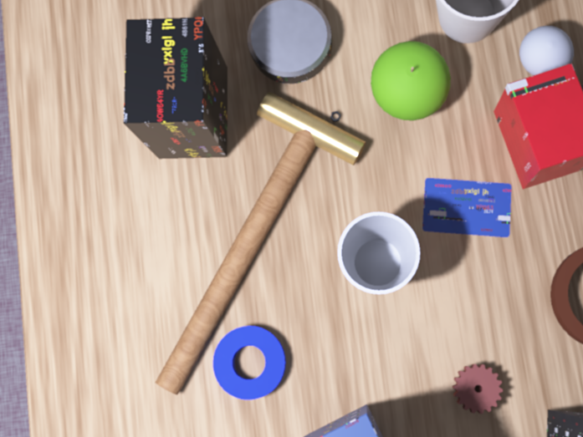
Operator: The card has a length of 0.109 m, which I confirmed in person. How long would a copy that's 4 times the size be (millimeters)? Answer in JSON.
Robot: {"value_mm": 436}
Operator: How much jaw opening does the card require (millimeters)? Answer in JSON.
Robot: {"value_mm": 69}
